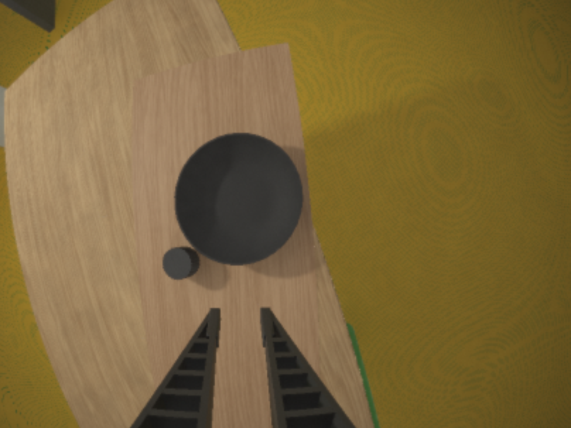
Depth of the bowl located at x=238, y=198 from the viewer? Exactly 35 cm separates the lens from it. 35 cm
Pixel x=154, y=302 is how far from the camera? 36 cm
